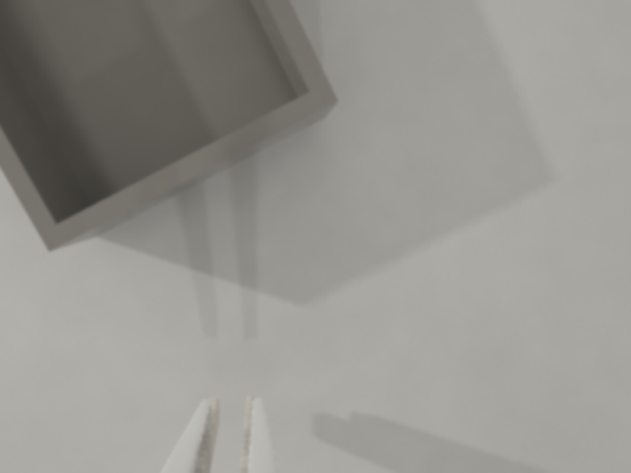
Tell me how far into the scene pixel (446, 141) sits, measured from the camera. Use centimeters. 13.7 centimeters.
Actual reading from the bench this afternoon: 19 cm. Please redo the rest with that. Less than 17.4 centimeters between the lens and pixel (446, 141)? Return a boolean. False
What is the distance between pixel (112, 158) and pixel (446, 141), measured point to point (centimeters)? 13.2 centimeters.
